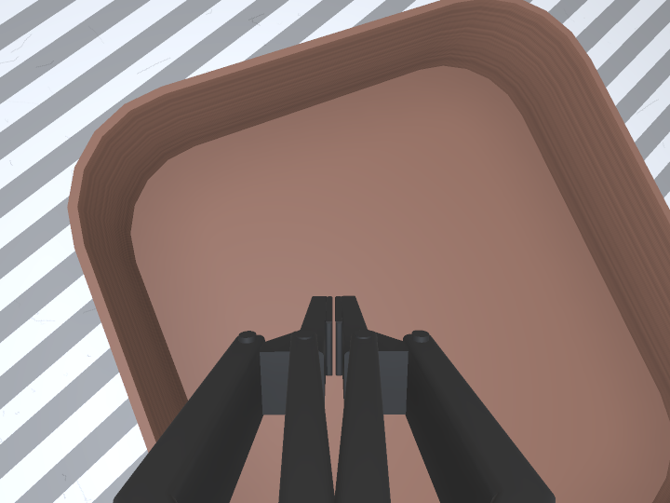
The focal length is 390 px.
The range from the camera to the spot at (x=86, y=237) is 15cm.
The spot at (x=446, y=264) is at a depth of 22cm.
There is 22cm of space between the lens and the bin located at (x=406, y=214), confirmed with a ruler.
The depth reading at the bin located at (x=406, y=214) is 22cm.
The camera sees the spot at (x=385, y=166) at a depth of 22cm.
